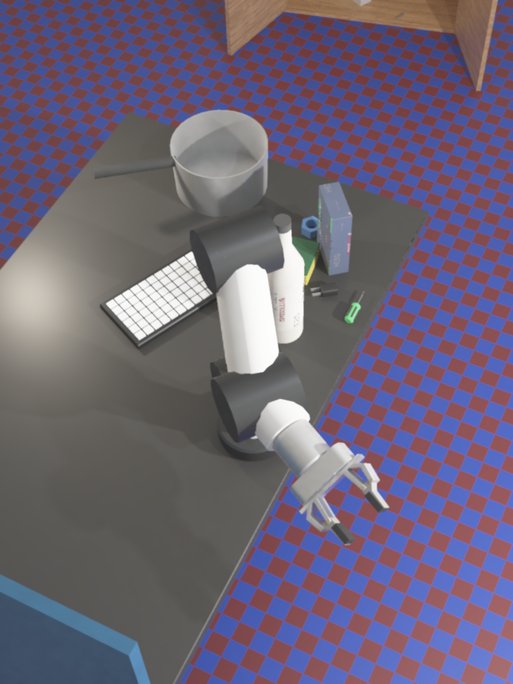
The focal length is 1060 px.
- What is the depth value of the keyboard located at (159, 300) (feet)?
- around 6.7 feet
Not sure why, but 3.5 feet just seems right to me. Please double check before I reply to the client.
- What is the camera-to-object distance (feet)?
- around 6.7 feet
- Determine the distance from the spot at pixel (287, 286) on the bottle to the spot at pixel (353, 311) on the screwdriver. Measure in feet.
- around 0.7 feet
